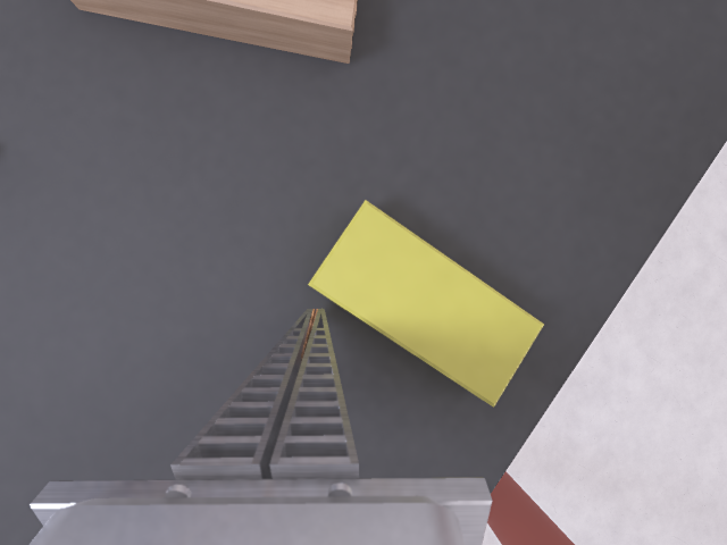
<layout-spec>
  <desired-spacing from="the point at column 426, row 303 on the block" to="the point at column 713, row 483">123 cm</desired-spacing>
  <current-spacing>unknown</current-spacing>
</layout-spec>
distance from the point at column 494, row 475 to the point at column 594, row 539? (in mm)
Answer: 1244
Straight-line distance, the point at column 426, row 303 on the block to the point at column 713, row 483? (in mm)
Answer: 1537
